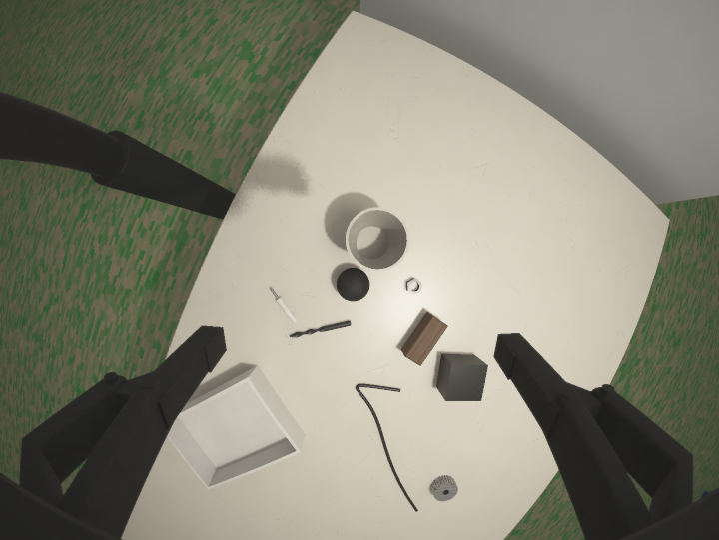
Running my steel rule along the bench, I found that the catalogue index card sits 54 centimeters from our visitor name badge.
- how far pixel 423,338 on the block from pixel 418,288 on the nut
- Around 6.7 centimeters.
